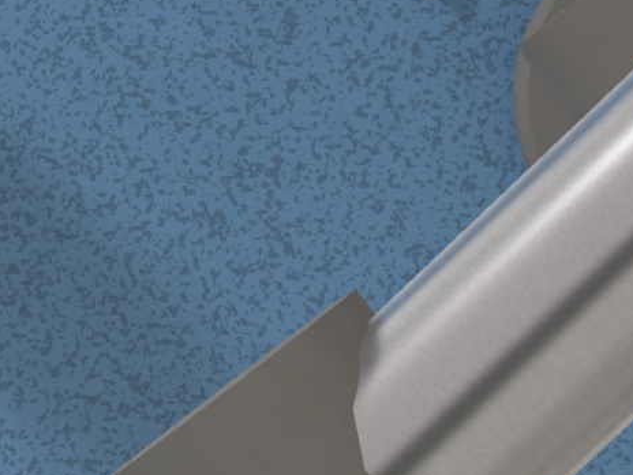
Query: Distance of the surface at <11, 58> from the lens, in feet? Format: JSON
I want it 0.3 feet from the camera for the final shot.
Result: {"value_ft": 10.2}
